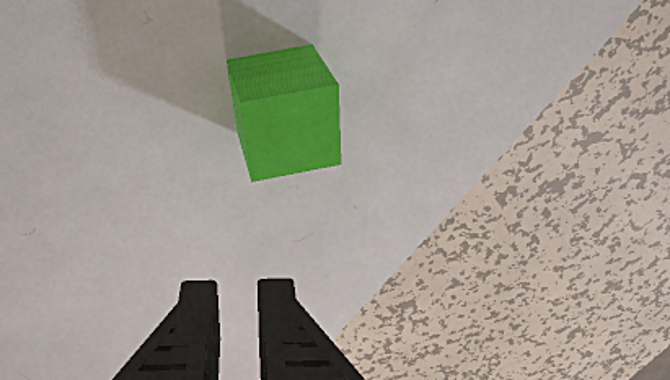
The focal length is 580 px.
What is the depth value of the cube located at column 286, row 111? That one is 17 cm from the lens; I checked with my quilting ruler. It's 17 cm, as stated.
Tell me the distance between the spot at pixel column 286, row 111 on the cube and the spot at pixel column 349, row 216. It comes to 9 cm.
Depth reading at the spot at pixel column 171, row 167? 21 cm from the camera.
